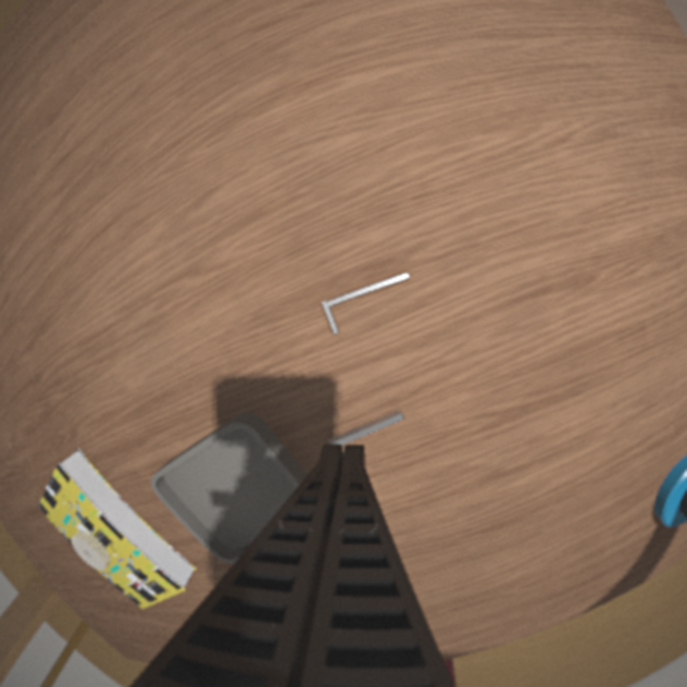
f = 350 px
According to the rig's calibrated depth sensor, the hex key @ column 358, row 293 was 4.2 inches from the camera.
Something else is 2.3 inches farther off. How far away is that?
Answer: 6.5 inches
